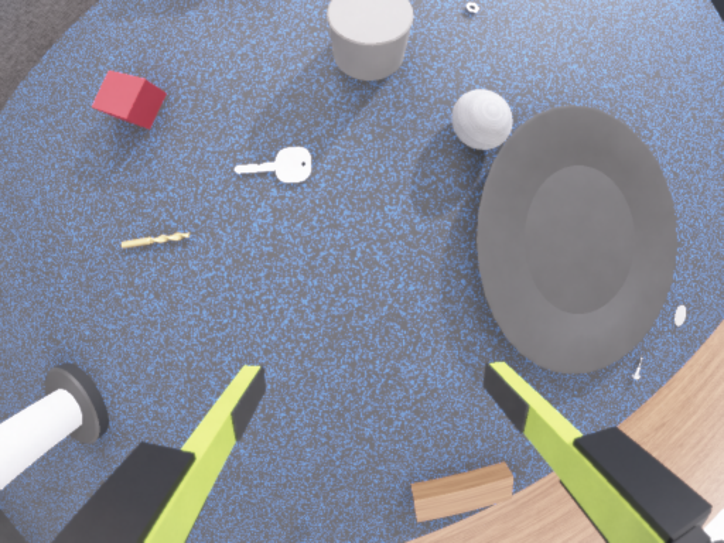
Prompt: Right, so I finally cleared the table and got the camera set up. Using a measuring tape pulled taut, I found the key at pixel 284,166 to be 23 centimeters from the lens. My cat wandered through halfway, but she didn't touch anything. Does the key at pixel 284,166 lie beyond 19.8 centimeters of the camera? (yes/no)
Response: Yes.

